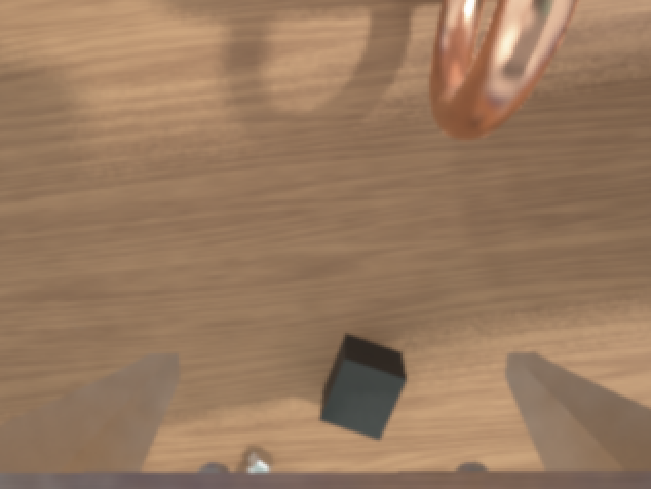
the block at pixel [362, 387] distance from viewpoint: 15 cm
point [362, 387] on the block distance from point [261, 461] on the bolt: 5 cm
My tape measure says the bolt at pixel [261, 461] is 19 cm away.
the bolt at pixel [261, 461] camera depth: 19 cm
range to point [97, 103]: 16 cm
